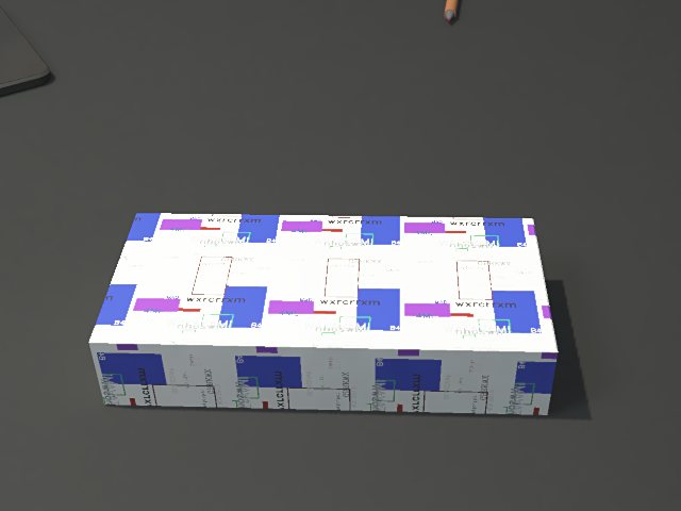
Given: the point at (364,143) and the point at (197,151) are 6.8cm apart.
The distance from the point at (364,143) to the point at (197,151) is 6.8cm.
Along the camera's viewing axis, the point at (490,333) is 26.1cm out.
